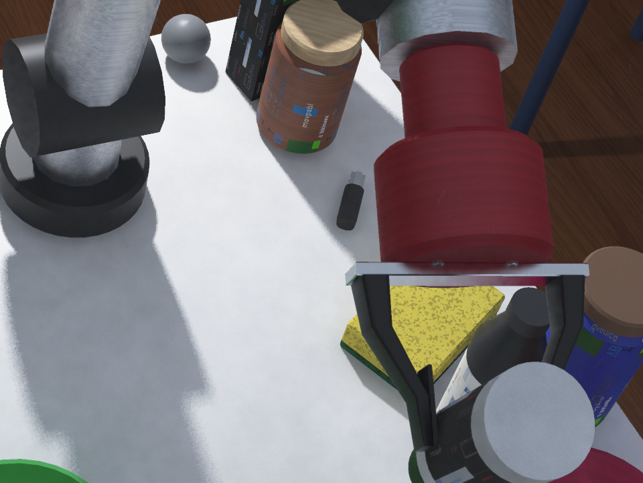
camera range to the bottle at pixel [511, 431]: 0.564m
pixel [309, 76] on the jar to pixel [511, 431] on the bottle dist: 0.59m
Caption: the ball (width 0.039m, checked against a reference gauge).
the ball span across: 0.039m
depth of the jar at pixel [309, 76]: 1.1m
